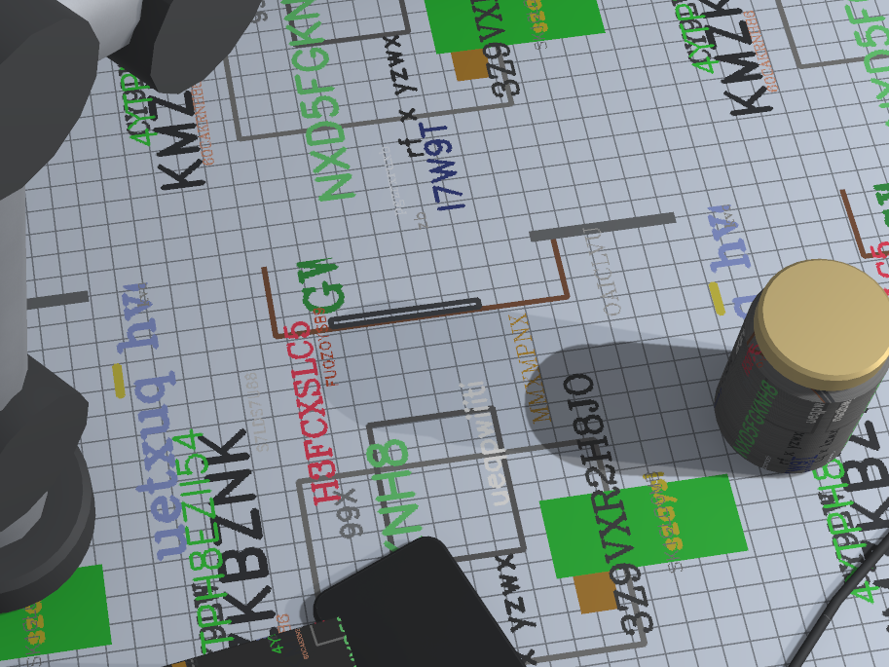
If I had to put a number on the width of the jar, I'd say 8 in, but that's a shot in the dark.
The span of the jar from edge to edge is 3 in.
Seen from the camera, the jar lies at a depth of 40 in.
